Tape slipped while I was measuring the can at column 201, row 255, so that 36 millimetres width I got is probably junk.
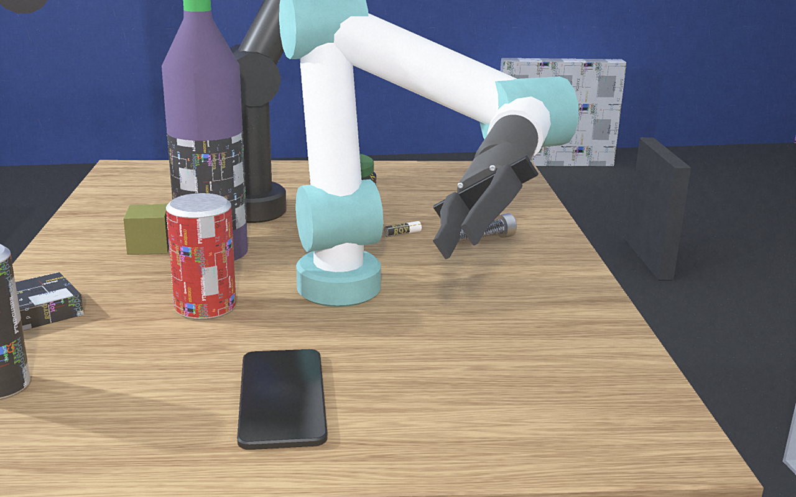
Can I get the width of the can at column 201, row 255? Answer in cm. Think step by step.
Depth ≈ 91.8 cm
Edge pixels: (170, 259), (233, 254)
Size in pixels = √((233 - 170)² + (259 - 254)²) = 63 px
Focal length ≈ 880 px
Actual size = depth × size in pixels / focal length = 91.8 × 63 / 880 = 6.6 cm
